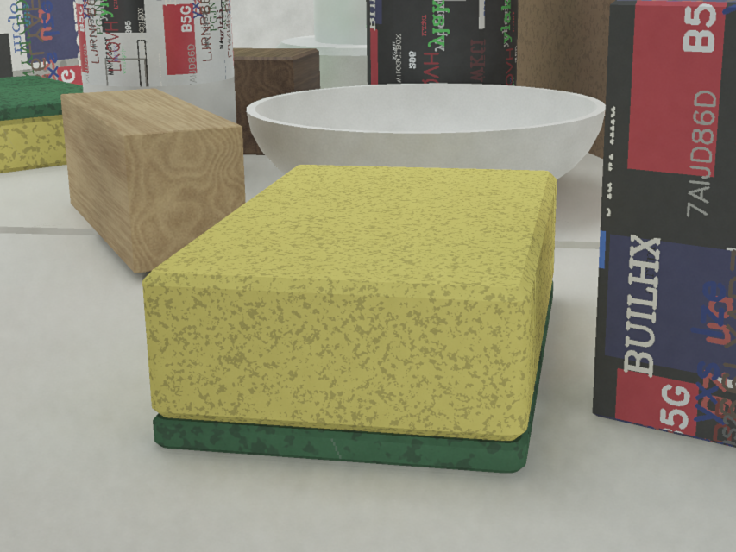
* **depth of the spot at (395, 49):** 47 cm
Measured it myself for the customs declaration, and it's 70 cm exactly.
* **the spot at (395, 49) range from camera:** 70 cm
